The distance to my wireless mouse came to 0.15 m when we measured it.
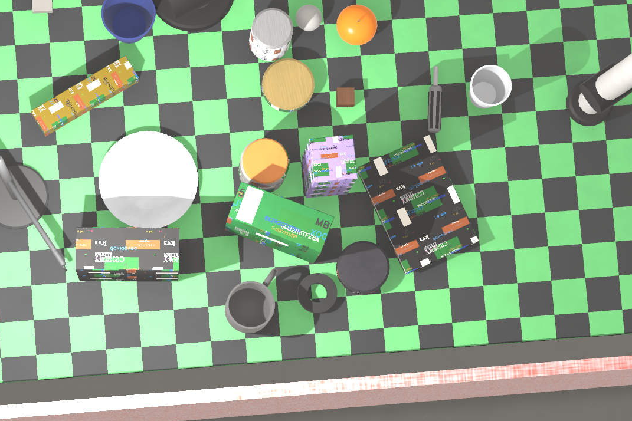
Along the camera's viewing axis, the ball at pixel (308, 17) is 4 m out.
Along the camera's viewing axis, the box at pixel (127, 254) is 3.7 m out.
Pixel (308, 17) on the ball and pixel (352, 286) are 0.4 m apart.
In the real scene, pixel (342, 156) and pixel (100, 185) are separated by 0.4 m, point to point.
